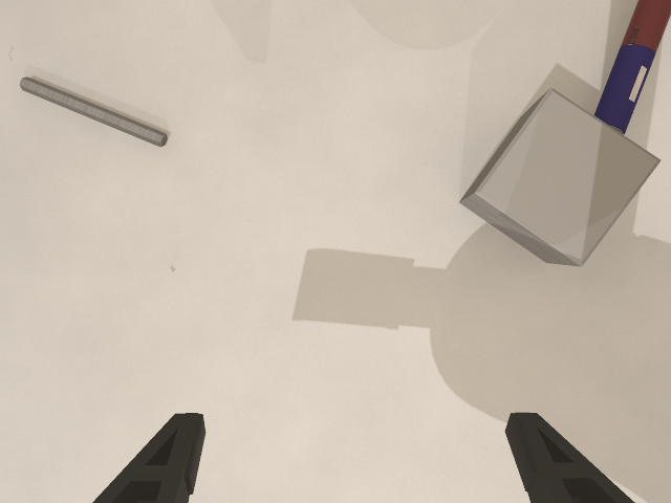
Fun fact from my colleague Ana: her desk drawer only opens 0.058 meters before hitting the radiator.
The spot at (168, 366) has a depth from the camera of 0.19 meters.
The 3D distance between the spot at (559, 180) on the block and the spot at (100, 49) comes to 0.161 meters.
